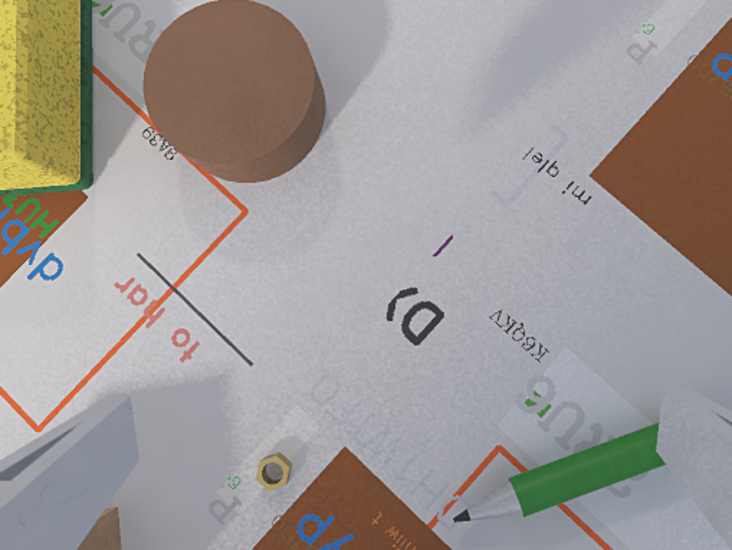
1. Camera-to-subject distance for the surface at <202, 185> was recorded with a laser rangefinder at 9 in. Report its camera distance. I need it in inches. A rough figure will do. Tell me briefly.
9 in, as you mentioned.
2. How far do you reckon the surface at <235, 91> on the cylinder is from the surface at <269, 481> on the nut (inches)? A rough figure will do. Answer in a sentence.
It comes to 6 in.
